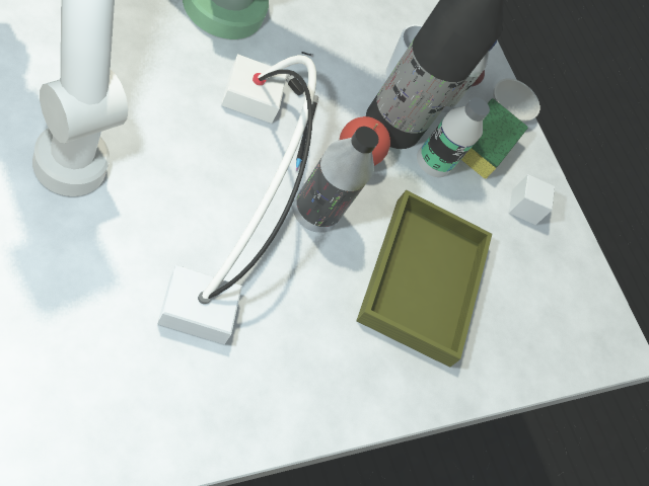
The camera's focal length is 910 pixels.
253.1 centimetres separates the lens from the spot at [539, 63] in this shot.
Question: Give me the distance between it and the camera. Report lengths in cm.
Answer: 253.1 centimetres

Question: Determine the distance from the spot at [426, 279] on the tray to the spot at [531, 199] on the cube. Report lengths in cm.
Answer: about 20.9 centimetres

